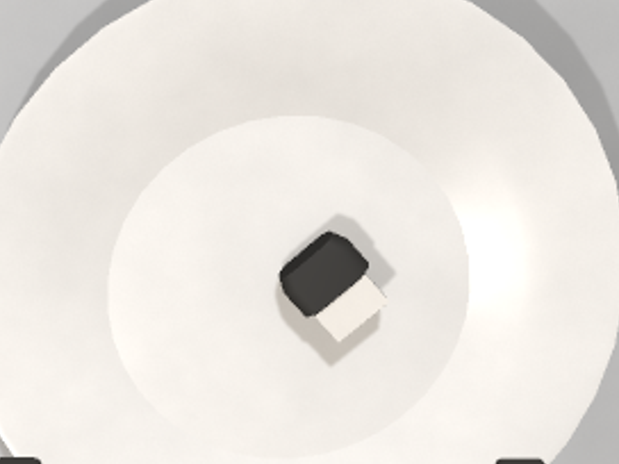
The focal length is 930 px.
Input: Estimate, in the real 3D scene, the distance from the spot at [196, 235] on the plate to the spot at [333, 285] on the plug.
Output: 5.3 cm.
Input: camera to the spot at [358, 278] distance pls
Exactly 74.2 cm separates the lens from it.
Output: 74.2 cm.
